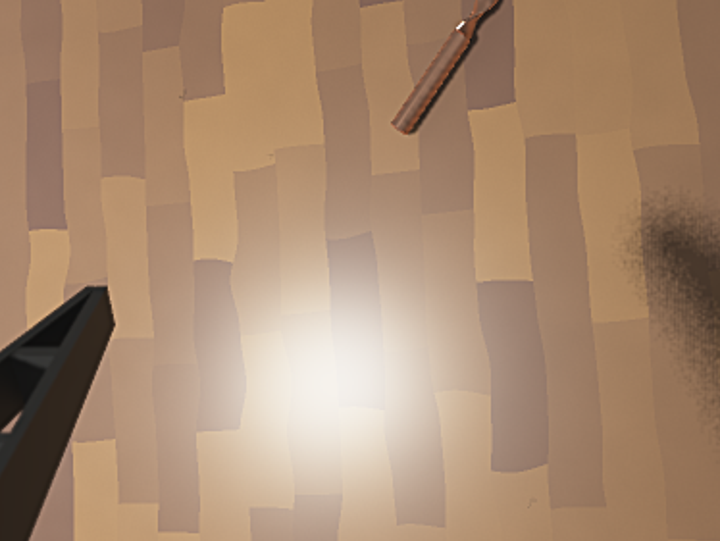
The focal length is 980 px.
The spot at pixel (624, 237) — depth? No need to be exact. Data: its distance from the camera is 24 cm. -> The distance between the lens and the spot at pixel (624, 237) is 24 cm.
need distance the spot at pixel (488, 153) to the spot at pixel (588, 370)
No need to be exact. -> Going straight from the spot at pixel (488, 153) to the spot at pixel (588, 370) covers 6 cm.
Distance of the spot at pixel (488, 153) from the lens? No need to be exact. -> Relative to the camera, the spot at pixel (488, 153) sits at a depth of 25 cm.
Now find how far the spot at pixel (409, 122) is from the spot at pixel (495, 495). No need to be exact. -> Taking depth into account, the spot at pixel (495, 495) and the spot at pixel (409, 122) are 10 cm apart.
